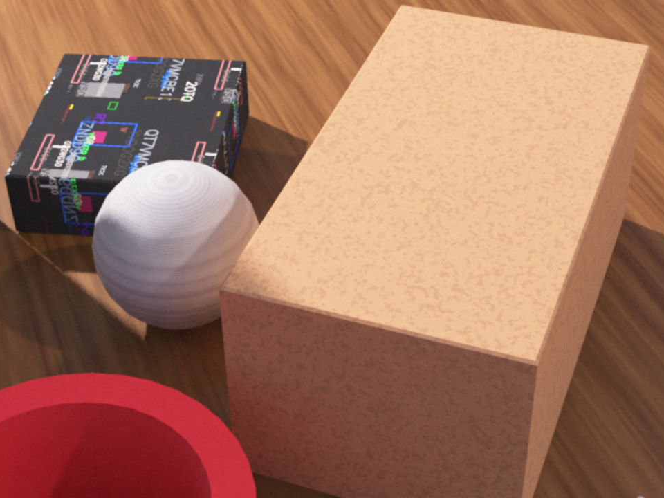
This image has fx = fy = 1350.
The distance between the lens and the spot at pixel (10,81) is 59 centimetres.
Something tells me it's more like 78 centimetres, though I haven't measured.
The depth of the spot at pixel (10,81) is 59 centimetres.
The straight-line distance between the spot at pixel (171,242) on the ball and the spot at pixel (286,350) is 7 centimetres.
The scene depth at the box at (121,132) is 51 centimetres.
